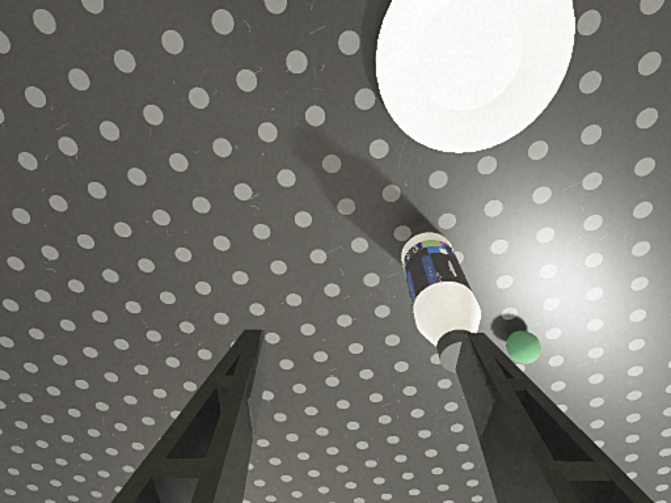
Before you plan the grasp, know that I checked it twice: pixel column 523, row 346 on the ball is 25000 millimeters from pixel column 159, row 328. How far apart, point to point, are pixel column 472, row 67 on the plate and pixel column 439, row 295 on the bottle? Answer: roughly 182 millimeters
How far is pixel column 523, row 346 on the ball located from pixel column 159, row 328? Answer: That 25000 millimeters doesn't fit this picture. I'd estimate 407 millimeters.
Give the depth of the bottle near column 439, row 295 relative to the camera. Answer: roughly 315 millimeters
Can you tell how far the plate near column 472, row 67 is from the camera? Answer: roughly 322 millimeters
